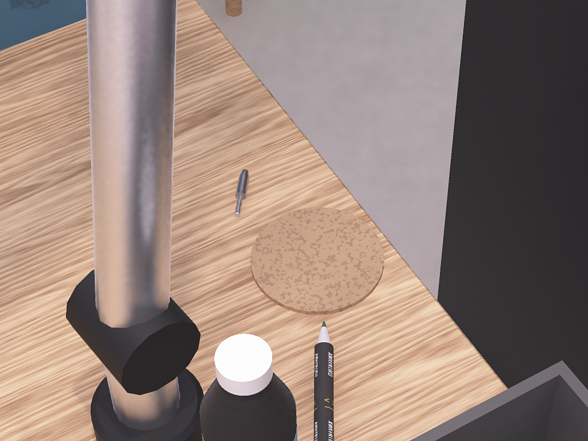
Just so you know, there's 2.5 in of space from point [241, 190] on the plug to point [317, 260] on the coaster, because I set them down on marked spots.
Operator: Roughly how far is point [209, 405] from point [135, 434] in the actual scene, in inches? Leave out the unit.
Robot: 3.5
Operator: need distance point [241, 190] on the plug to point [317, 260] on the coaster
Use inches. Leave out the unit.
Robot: 2.5
